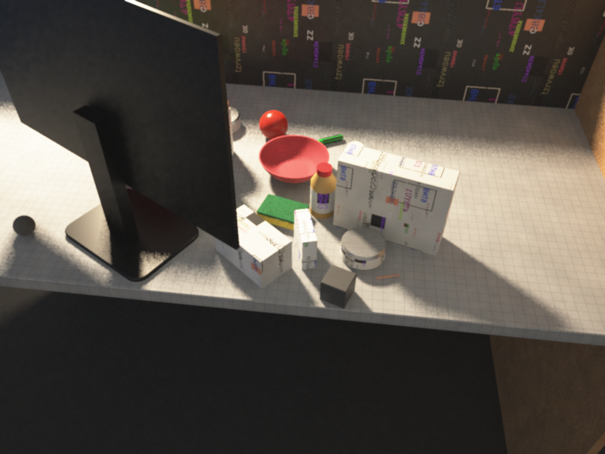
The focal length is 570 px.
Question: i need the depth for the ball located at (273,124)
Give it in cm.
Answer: 127.8 cm

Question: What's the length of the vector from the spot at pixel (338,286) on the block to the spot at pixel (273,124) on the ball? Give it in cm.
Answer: 48.2 cm

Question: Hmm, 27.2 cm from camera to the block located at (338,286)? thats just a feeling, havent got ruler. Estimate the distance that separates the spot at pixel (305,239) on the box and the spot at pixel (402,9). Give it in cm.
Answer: 65.9 cm

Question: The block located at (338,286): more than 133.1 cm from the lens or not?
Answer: Nope

